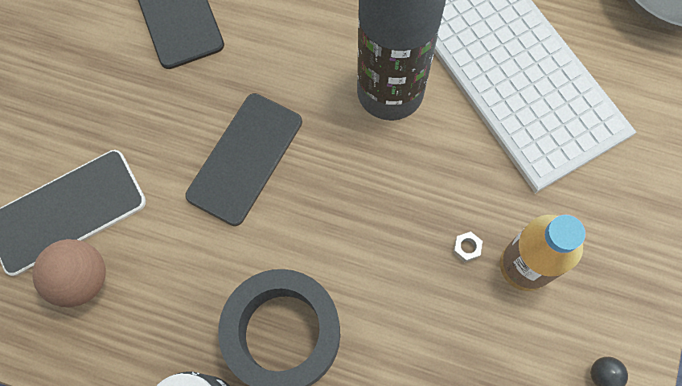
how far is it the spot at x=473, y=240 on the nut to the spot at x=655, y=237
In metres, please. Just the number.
0.192

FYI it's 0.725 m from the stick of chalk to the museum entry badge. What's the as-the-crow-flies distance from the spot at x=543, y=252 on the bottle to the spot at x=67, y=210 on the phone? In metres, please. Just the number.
0.481

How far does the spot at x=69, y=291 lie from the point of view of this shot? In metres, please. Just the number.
0.612

